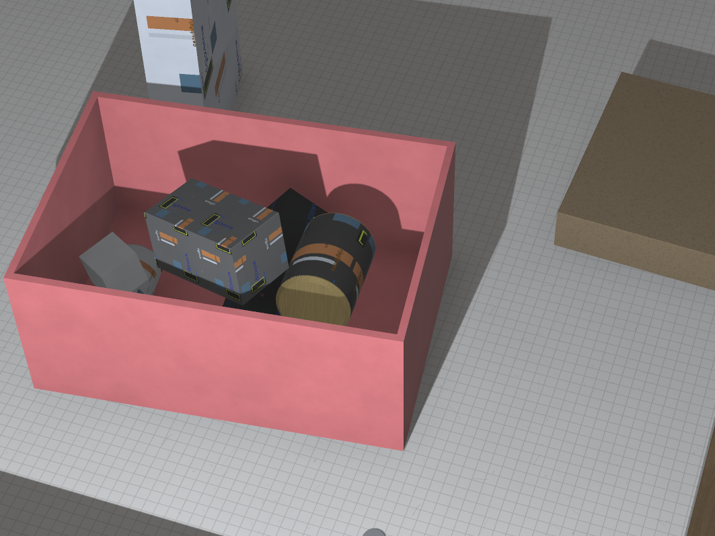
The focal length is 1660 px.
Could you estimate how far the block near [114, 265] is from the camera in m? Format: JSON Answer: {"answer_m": 1.65}
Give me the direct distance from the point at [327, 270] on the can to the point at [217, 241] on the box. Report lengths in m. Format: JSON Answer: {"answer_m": 0.11}
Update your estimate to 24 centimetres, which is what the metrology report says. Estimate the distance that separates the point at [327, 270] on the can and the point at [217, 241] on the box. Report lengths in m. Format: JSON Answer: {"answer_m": 0.24}
